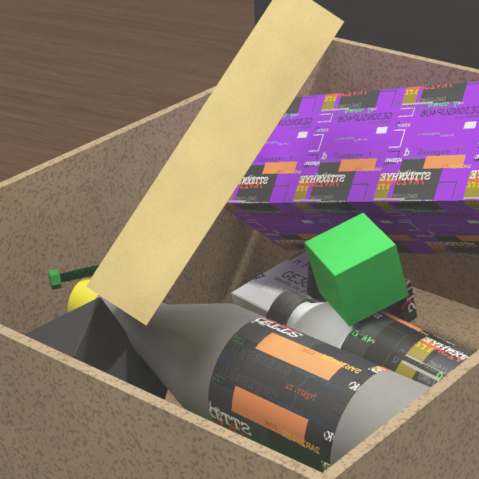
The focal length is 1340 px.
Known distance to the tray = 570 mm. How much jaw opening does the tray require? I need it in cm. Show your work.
Depth = 57.0 cm (your figure)
Opposite edges: (185, 134), (245, 173)
Size in pixels = sqrt((245 - 185)^2 + (173 - 134)^2) = 72 px
True size = depth * size in pixels / focal length = 57.0 * 72 / 1340 = 3.1 cm
